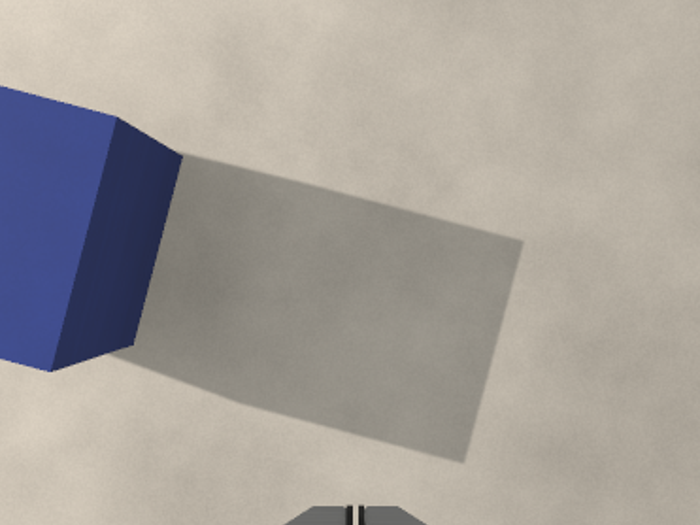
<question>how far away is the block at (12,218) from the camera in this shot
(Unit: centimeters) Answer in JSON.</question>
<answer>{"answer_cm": 16.2}</answer>
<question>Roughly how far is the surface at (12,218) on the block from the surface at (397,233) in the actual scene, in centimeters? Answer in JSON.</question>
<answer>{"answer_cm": 10.3}</answer>
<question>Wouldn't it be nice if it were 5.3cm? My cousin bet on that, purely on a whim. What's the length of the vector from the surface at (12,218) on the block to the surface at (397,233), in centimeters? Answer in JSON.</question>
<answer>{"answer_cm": 10.3}</answer>
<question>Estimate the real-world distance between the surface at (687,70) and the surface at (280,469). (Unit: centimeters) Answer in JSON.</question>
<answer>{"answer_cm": 16.6}</answer>
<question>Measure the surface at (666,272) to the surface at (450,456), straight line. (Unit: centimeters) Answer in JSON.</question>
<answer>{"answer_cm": 8.3}</answer>
